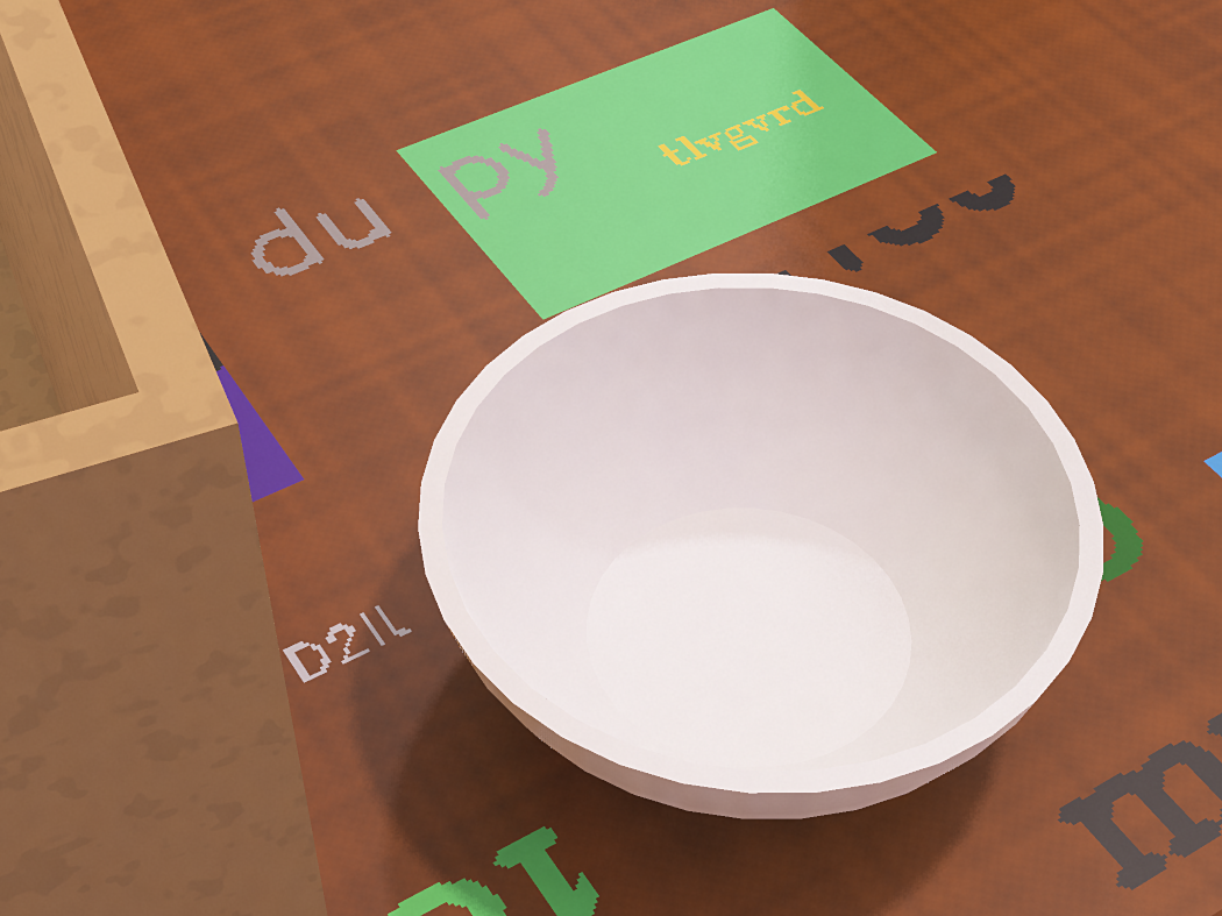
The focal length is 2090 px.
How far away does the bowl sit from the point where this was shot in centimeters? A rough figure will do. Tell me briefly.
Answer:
The camera is separated from the bowl by 30 centimeters.
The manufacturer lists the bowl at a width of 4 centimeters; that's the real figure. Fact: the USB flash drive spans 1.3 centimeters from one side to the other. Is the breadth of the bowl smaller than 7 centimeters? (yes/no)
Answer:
Yes.
